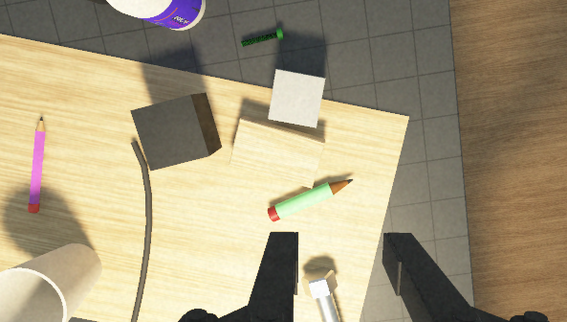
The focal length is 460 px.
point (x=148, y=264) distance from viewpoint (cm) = 50.1
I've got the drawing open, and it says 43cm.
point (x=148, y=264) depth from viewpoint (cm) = 43
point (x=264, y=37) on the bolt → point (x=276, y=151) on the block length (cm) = 9.3
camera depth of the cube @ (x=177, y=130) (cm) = 35.6
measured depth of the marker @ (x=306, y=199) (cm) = 39.4
